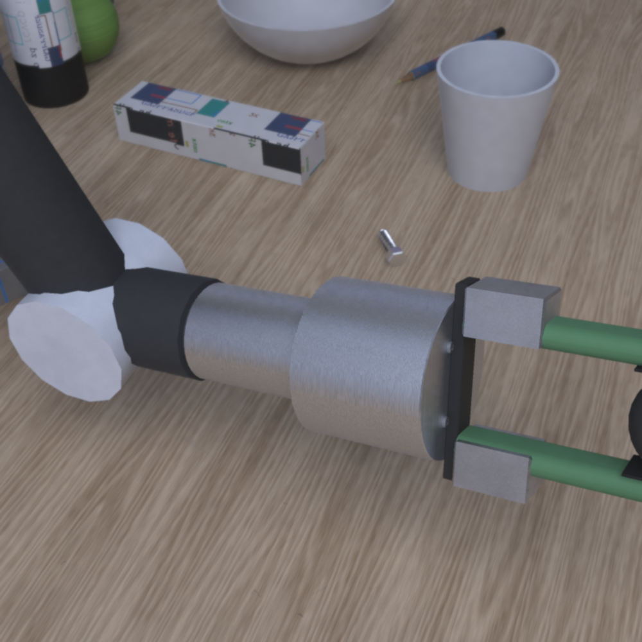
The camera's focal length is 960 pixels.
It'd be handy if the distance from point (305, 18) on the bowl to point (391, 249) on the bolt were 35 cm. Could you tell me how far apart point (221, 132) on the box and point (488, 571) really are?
approx. 42.2 cm
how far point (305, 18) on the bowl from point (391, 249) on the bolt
approx. 39.7 cm
